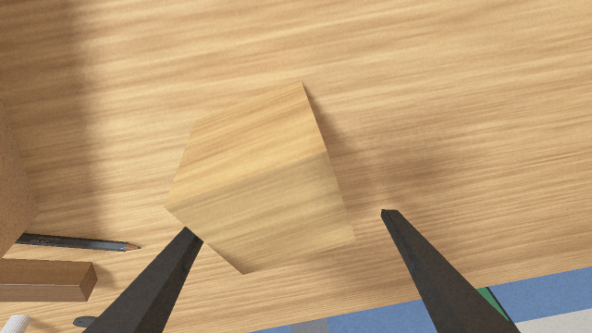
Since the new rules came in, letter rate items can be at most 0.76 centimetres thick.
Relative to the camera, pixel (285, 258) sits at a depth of 12 centimetres.
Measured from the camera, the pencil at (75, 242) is 18 centimetres away.
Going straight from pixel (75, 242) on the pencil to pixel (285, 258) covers 17 centimetres.
